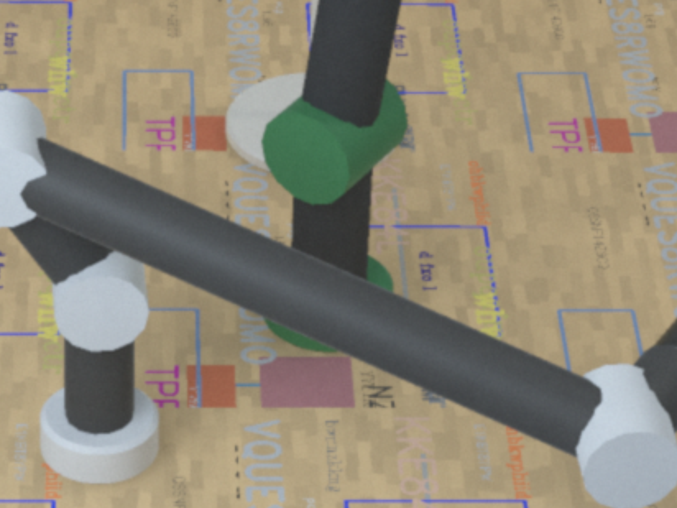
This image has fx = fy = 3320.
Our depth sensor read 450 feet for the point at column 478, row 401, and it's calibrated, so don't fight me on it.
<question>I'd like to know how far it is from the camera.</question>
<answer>About 7.2 feet, going by the photo. Is 450 feet a typo?</answer>
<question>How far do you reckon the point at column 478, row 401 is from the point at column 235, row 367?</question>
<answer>1.2 feet</answer>
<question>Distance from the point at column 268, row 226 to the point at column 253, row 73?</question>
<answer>0.7 feet</answer>
